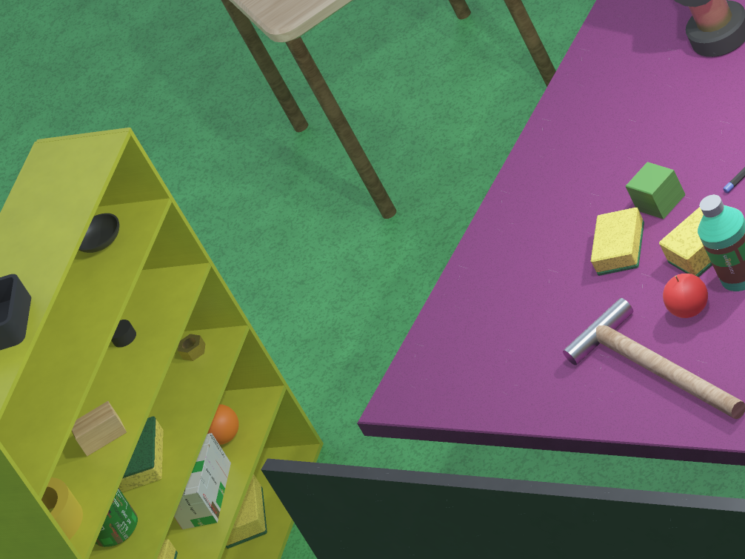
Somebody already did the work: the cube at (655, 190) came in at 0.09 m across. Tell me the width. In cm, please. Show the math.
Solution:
Real size ~ 9.0 cm (given)
Answer: 9.0 cm
